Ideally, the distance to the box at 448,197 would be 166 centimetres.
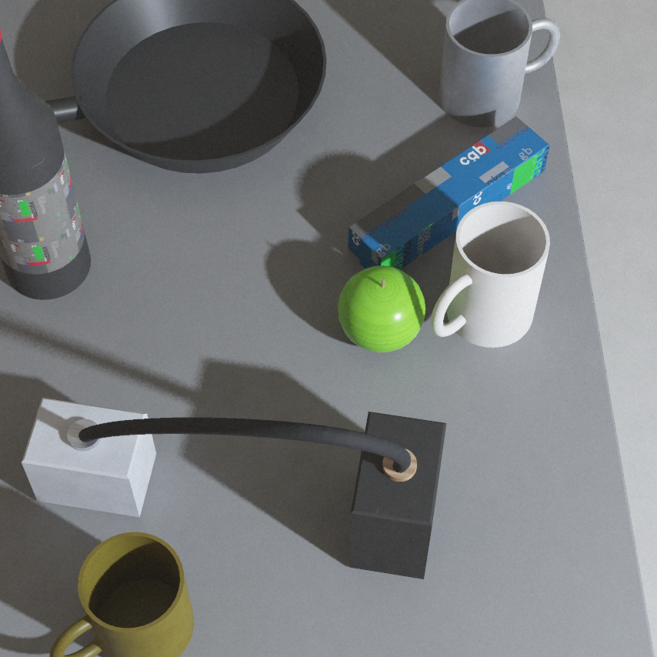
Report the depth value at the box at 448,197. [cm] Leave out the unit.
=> 122.5
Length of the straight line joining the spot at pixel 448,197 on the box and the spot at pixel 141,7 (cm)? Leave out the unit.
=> 37.7
